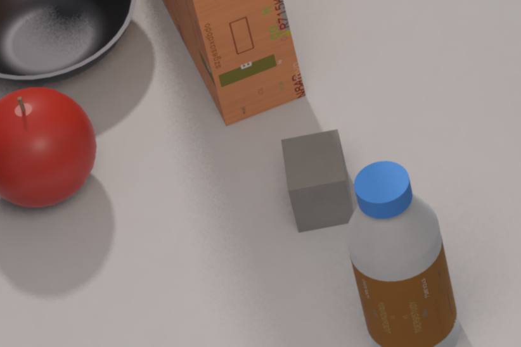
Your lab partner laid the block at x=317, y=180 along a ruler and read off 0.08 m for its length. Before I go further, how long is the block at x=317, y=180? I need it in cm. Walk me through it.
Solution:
Actual span = 8.0 cm, as given
Answer: 8.0 cm
